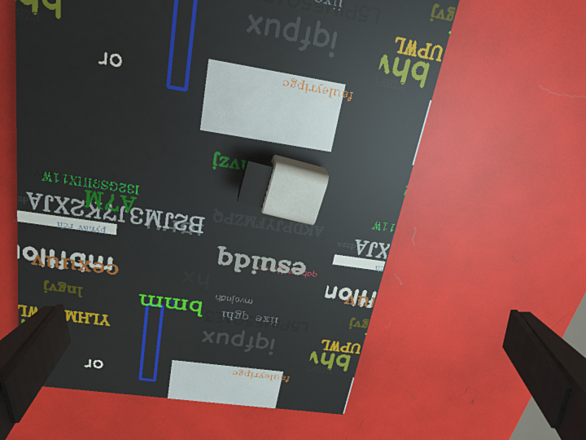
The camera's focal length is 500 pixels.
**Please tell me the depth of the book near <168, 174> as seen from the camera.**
8.3 in

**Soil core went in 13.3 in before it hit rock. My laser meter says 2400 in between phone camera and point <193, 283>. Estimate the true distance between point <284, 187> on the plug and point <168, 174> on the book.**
2 in

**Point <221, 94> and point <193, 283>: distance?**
3.4 in

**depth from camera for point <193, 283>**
2400 in can't be right. It looks like about 9.1 in.

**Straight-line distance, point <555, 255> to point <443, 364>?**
3.2 in

